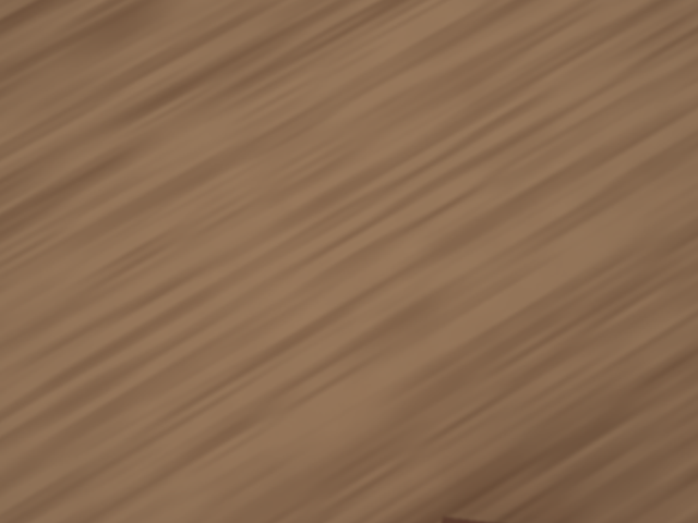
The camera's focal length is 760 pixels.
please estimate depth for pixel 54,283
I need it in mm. About 197 millimeters from the camera.
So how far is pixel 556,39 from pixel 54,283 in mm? Looks like 140 millimeters.
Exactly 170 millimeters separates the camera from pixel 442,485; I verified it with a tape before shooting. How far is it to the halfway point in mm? Going by the figure you gave, it's 85 millimeters.
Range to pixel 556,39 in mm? 188 millimeters from the camera.
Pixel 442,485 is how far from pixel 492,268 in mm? I get 51 millimeters.
